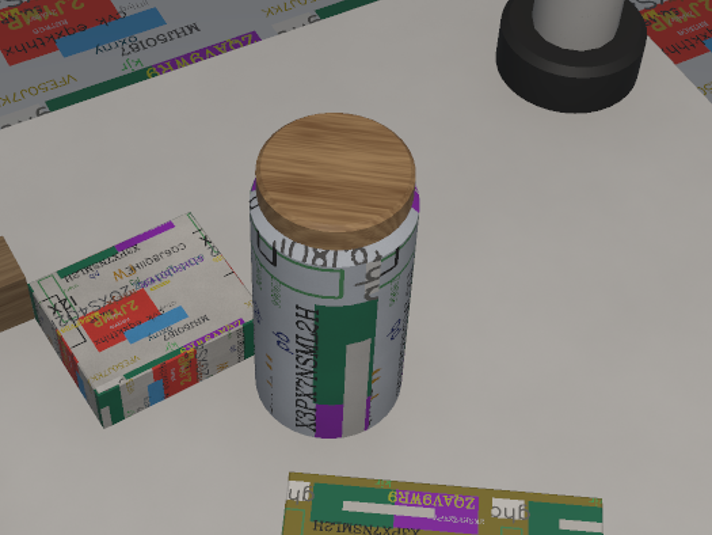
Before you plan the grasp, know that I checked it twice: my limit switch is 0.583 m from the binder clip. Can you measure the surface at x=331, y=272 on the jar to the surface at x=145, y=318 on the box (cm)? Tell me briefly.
approx 13.9 cm

